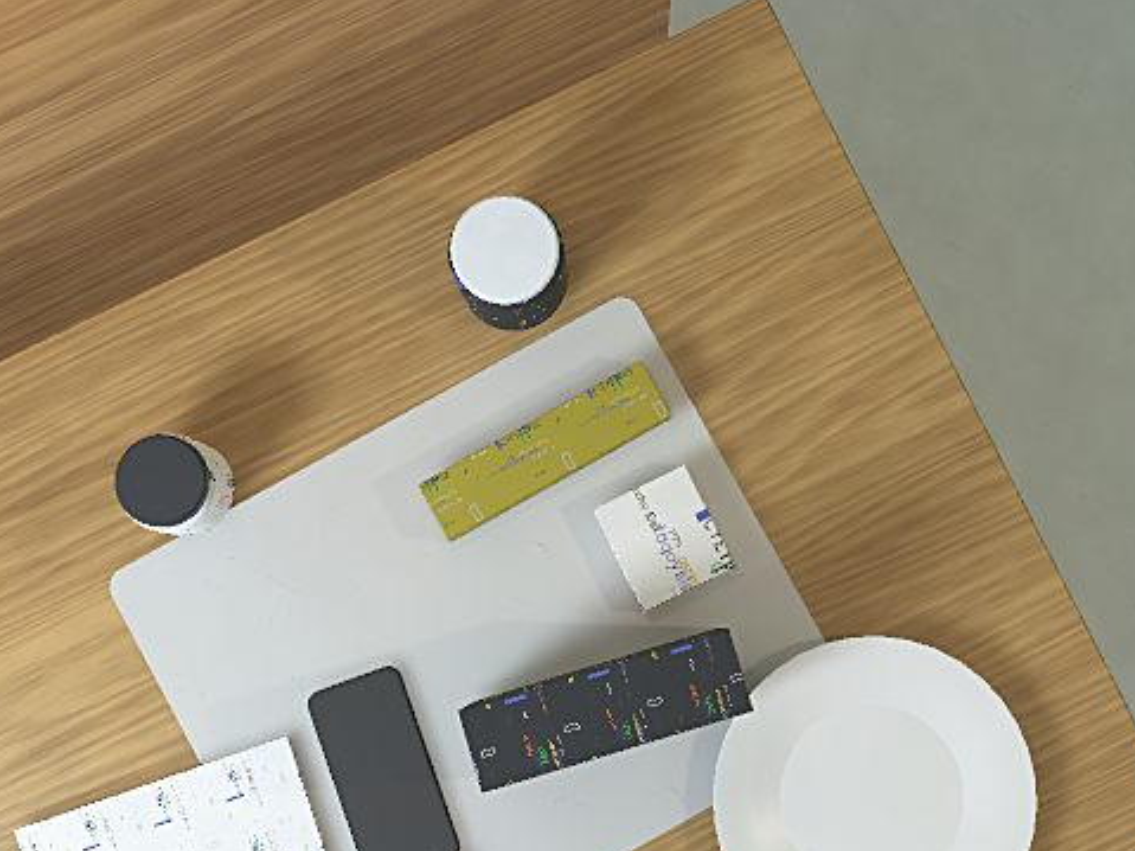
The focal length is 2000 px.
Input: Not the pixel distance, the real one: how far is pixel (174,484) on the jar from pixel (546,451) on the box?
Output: Approximately 0.28m.
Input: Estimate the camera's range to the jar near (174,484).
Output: It's 1.47m away.
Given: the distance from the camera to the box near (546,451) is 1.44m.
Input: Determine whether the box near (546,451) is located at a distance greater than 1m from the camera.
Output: Yep
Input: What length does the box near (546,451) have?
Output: It's 0.18m long.
